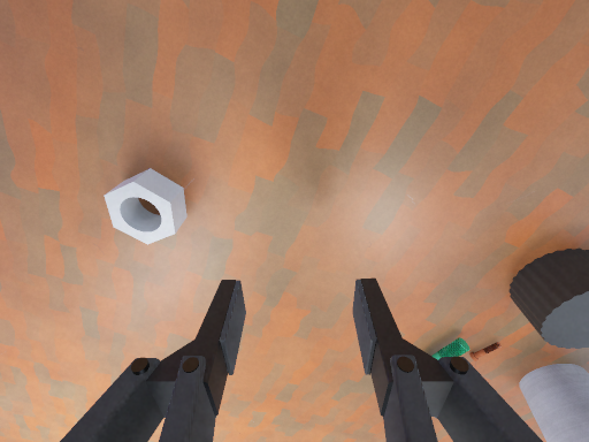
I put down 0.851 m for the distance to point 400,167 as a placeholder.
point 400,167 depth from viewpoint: 0.138 m
